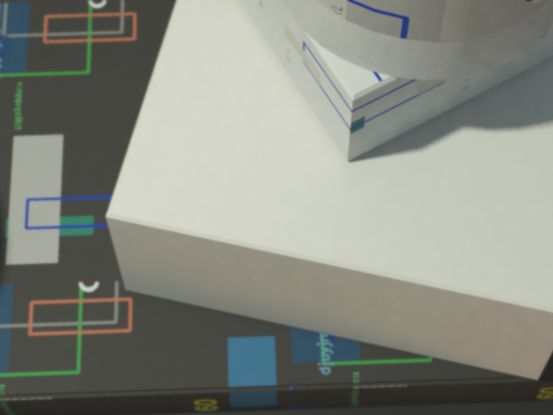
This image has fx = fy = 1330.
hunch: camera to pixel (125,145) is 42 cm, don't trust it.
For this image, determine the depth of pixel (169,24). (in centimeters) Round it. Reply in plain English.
The camera is 33 cm from pixel (169,24).

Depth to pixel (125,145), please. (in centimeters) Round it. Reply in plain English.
That's 36 cm.

